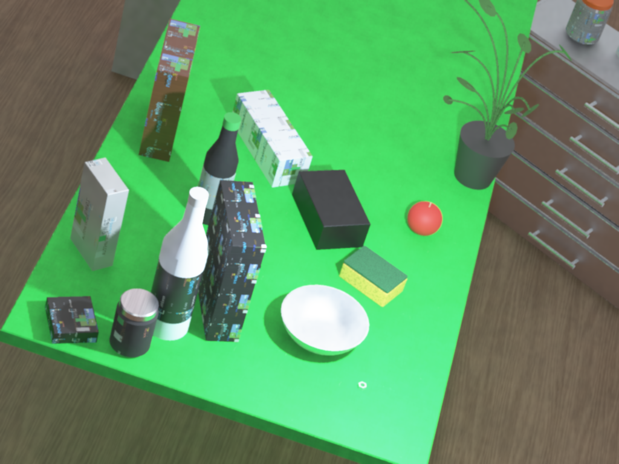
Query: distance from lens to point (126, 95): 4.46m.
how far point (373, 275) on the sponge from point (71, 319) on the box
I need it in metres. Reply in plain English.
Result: The distance from point (373, 275) on the sponge to point (71, 319) on the box is 0.56m.
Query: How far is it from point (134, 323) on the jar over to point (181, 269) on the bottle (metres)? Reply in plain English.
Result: A string stretched from point (134, 323) on the jar to point (181, 269) on the bottle would measure 0.12m.
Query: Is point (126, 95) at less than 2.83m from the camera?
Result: No
